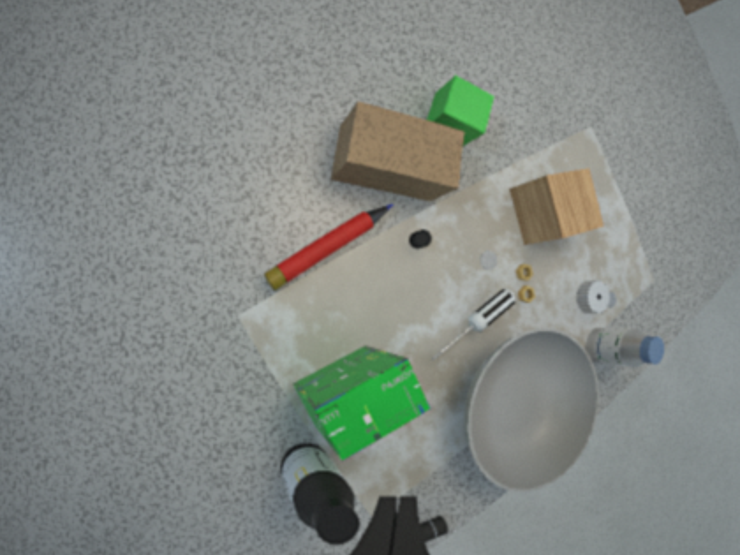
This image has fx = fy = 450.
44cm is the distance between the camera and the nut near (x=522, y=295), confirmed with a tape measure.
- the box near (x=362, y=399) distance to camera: 28.9cm
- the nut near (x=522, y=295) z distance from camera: 44cm
